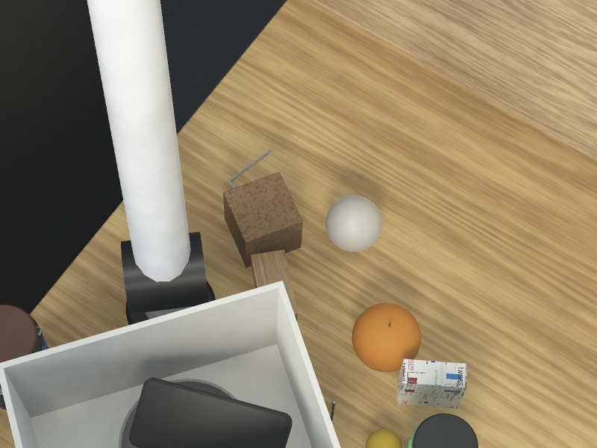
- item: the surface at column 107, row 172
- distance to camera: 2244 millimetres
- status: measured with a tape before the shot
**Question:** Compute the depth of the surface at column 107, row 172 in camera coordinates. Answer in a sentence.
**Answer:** The stated value is 2244 millimetres.

